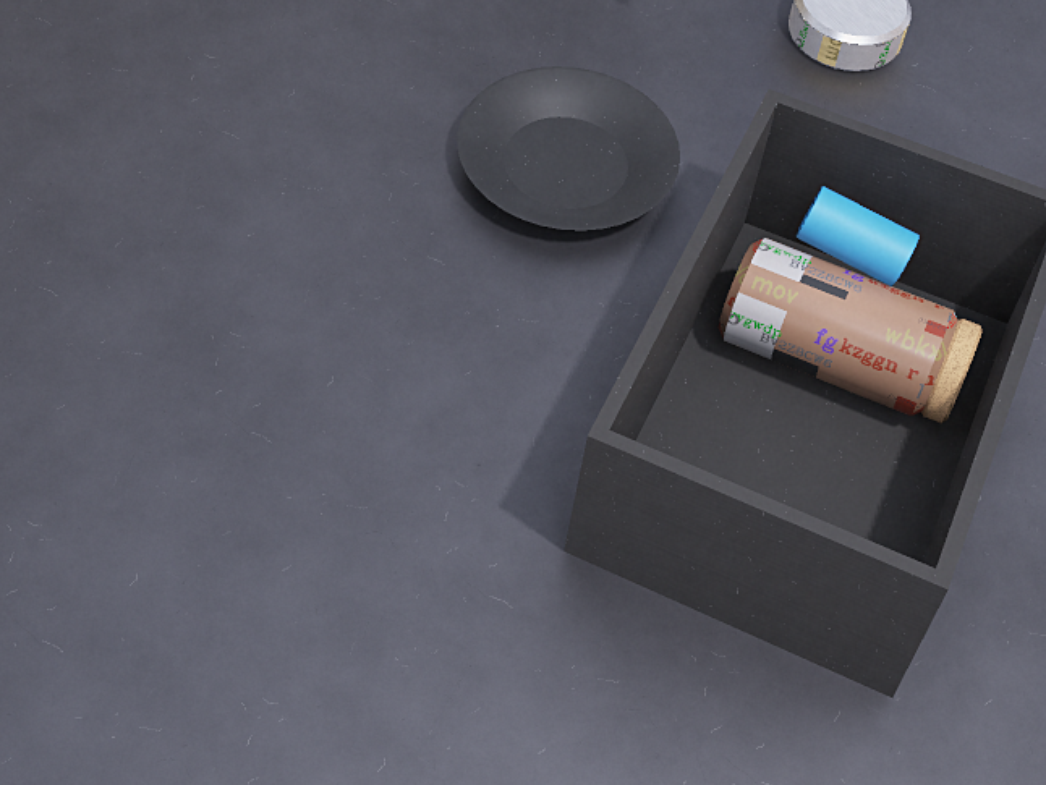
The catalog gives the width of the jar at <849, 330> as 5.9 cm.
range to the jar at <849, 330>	98.2 cm
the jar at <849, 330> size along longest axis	12.7 cm
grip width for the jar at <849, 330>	5.9 cm
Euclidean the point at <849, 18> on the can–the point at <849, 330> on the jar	27.3 cm
